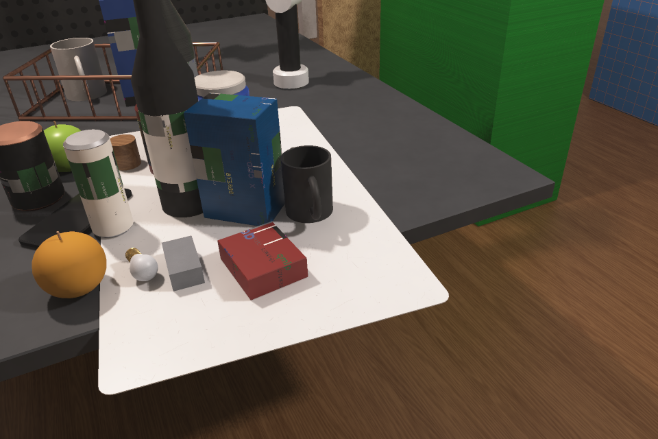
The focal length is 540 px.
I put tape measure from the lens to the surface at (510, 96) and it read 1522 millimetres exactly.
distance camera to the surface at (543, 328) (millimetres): 1368
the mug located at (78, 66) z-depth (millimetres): 1063
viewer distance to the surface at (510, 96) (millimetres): 1522
